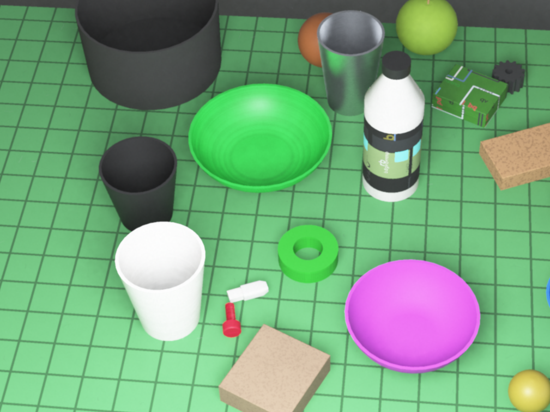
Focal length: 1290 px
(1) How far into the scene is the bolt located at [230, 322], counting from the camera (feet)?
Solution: 4.3 ft
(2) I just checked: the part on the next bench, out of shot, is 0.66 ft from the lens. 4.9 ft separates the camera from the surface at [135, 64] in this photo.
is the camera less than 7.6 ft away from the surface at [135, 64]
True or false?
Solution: True
